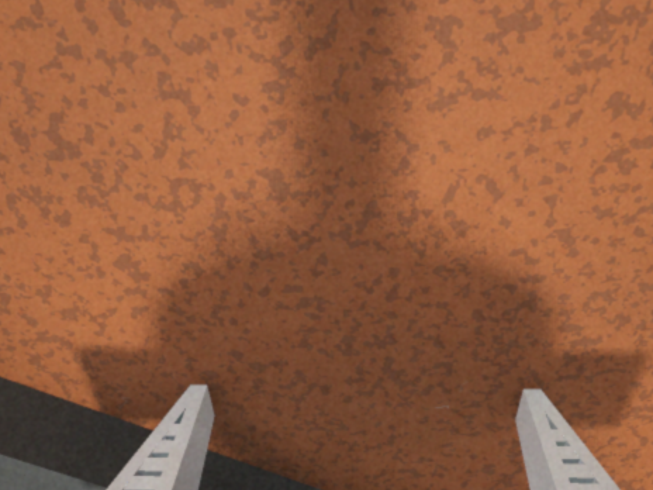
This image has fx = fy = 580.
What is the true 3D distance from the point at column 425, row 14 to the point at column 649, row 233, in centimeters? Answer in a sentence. The segment joining the point at column 425, row 14 and the point at column 649, row 233 has a length of 5.6 cm.
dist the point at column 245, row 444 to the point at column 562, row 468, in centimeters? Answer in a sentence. The 3D distance between the point at column 245, row 444 and the point at column 562, row 468 comes to 7.4 cm.
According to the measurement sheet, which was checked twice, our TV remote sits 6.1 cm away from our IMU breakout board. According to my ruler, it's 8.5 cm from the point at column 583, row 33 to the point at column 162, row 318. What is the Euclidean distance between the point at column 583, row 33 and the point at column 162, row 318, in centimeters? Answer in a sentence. The 3D distance between the point at column 583, row 33 and the point at column 162, row 318 comes to 8.5 cm.
